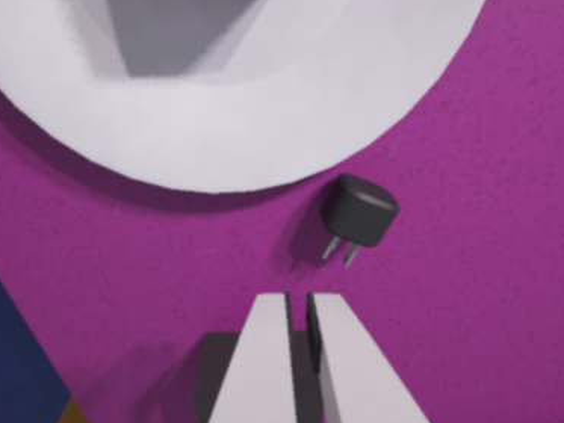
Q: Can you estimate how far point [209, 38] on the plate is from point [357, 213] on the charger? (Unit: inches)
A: I'd say 4.1 inches.
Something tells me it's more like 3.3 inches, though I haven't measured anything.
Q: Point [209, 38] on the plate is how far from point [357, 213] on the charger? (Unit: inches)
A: Close to 4.1 inches.
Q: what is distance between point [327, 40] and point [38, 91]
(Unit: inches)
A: I get 5.1 inches.
